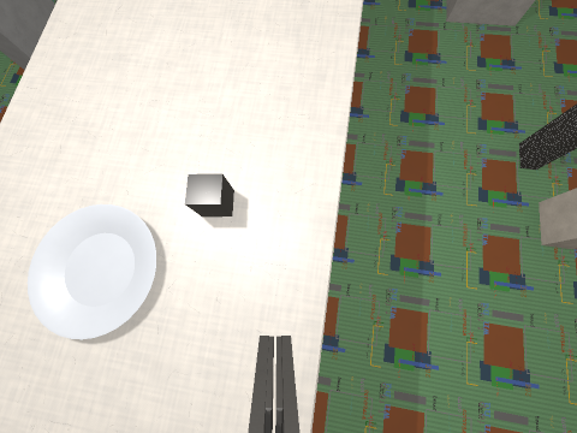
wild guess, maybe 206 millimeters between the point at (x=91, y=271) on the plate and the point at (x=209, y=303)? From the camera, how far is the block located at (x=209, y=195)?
about 339 millimeters
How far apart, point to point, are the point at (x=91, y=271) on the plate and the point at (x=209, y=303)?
about 170 millimeters
